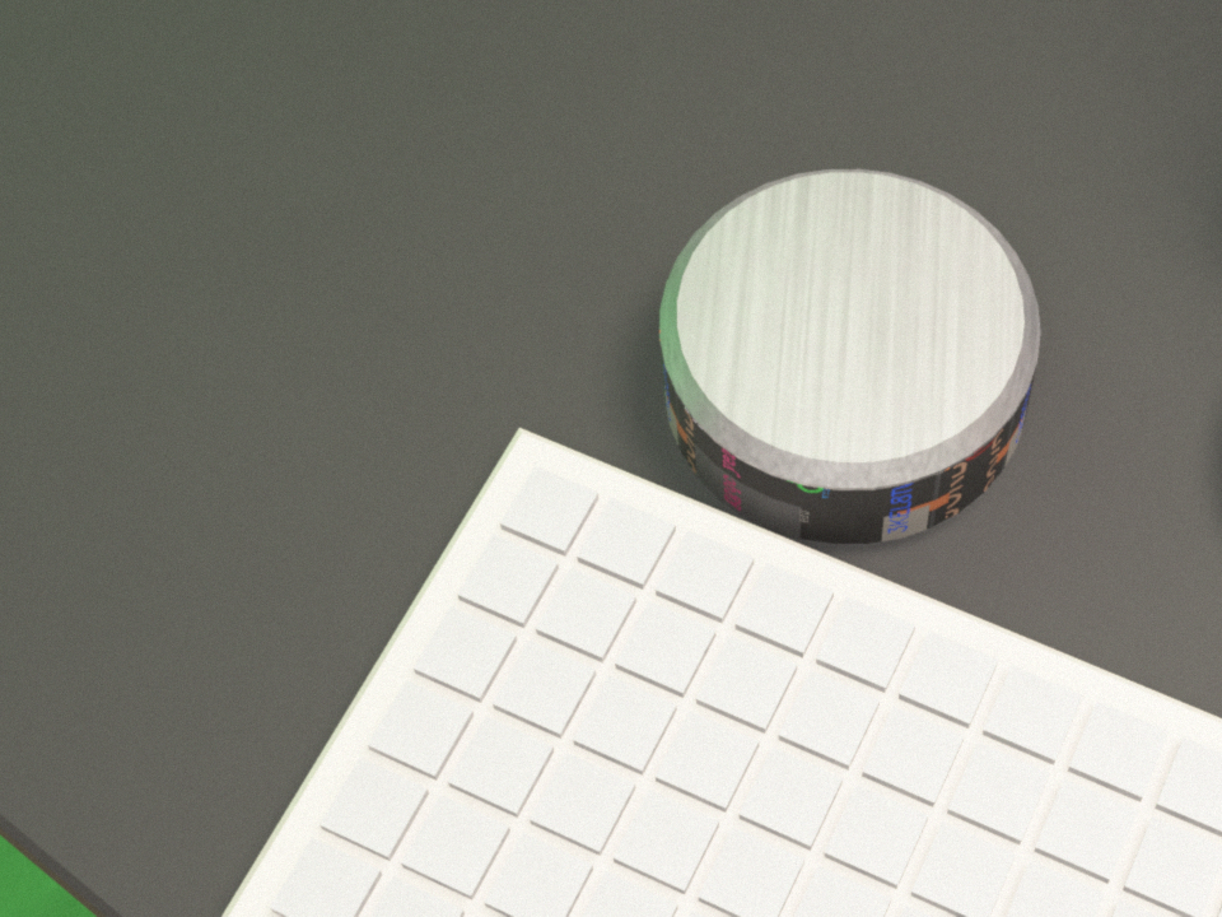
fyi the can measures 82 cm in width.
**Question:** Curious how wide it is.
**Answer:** It looks closer to 82 mm, so I'd double-check that 82 cm.

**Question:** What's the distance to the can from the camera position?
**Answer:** ~453 mm.

